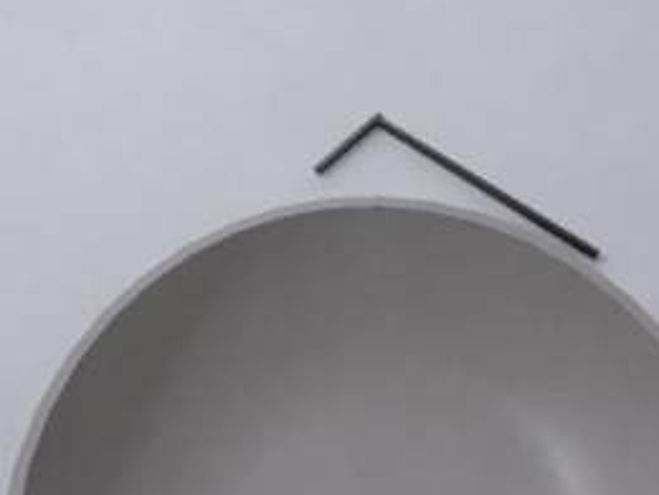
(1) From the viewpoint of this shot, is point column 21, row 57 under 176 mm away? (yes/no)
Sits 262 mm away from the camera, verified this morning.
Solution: No
